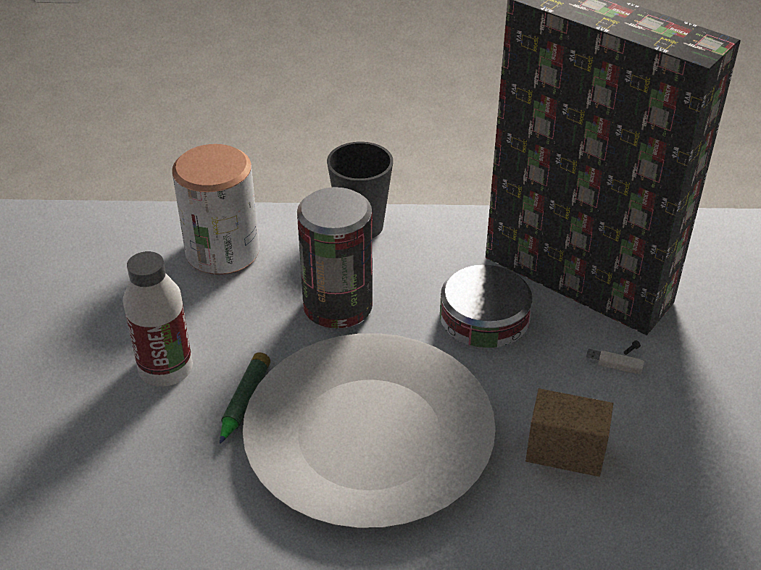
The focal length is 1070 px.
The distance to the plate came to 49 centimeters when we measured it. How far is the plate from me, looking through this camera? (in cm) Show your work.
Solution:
Distance = 49.0 cm (from the question)
There's nothing to calculate: the depth is 49.0 cm.
